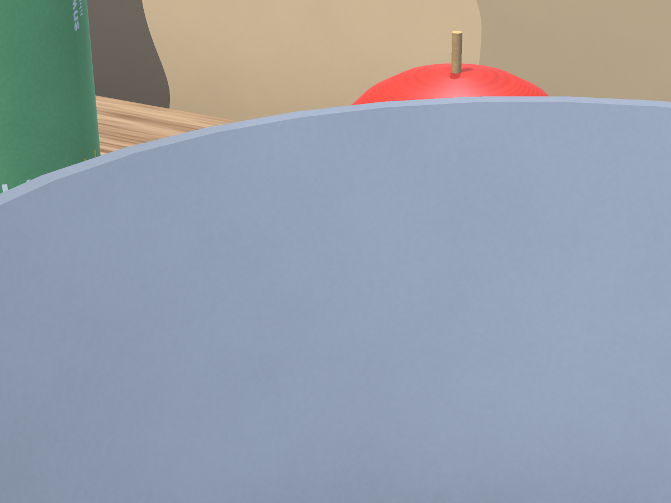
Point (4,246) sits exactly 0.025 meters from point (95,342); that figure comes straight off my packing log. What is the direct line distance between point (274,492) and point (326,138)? 0.062 meters
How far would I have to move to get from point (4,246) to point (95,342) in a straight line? 0.025 meters
